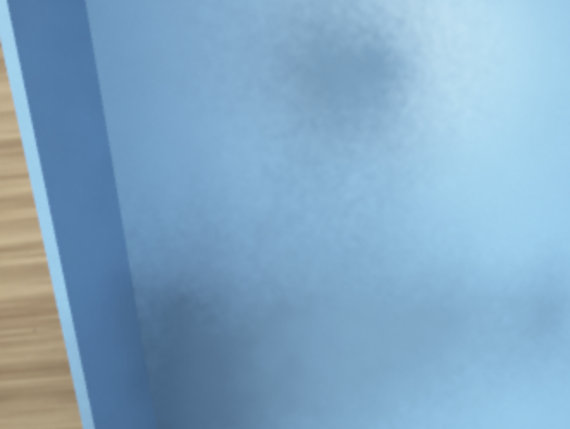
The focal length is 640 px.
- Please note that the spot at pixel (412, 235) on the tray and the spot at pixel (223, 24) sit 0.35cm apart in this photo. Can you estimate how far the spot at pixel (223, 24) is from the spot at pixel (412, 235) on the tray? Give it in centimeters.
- That 0.35cm doesn't fit this picture. I'd estimate 8.2cm.
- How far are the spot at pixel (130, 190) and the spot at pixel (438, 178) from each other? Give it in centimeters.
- 9.6cm
